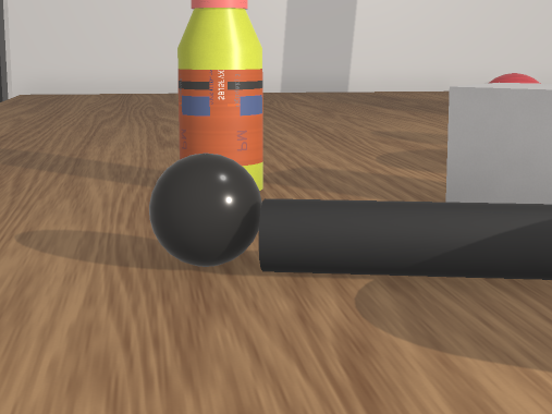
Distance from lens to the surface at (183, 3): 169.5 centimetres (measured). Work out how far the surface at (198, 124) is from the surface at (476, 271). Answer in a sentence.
The 3D distance between the surface at (198, 124) and the surface at (476, 271) comes to 25.2 centimetres.
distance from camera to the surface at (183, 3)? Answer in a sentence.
The depth at the surface at (183, 3) is 169.5 centimetres.
